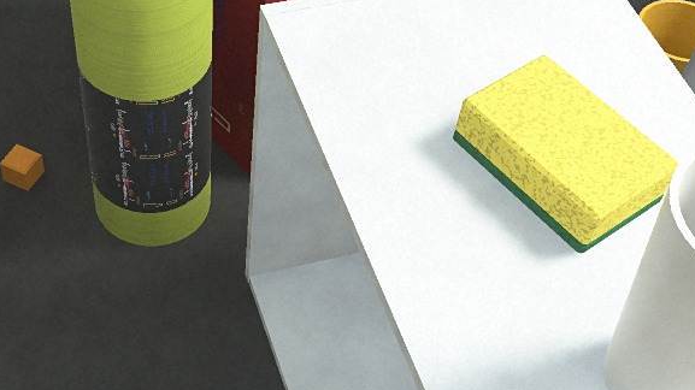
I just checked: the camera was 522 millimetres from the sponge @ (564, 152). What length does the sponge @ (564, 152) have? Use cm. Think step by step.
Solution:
Distance from the camera ≈ 52.2 cm (from the question)
Opposite edges: (491, 83), (637, 216)
Span in pixels = √((637 - 491)² + (216 - 83)²) = 197 px
Focal length ≈ 1110 px
True span = distance from the camera × span in pixels / focal length = 52.2 × 197 / 1110 = 9.3 cm
